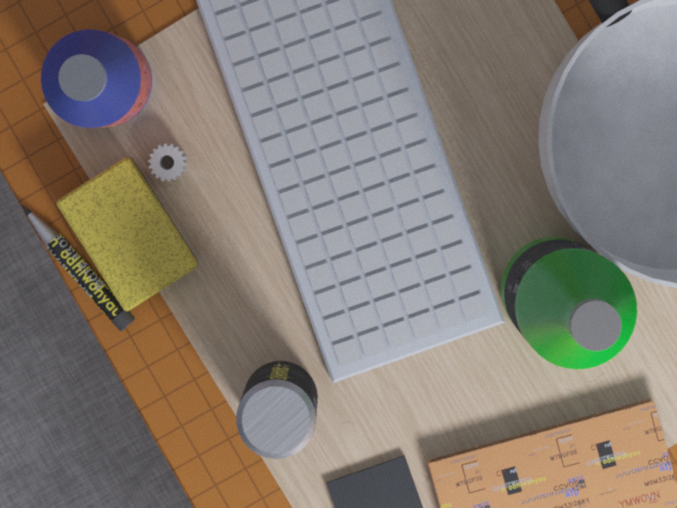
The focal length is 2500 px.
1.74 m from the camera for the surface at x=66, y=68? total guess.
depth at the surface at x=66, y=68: 1.61 m
